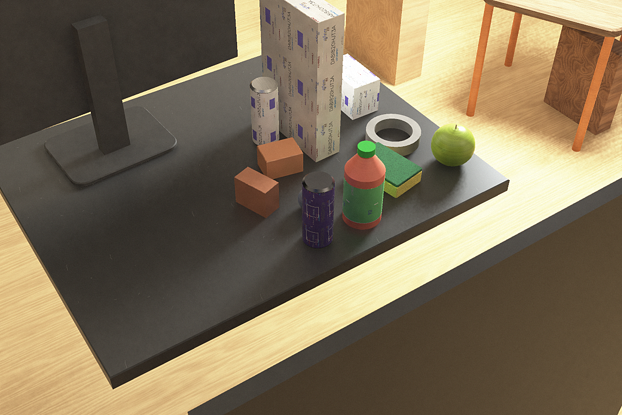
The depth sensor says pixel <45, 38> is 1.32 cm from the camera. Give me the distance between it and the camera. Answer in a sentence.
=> It looks closer to 1.32 meters, so I'd double-check that 1.32 cm.
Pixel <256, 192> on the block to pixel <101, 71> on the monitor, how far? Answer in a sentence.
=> The distance is about 0.35 meters.
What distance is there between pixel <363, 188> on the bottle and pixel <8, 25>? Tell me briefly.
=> About 0.64 meters, straight-line.
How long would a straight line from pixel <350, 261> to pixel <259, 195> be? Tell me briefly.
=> Looks like 0.2 meters.
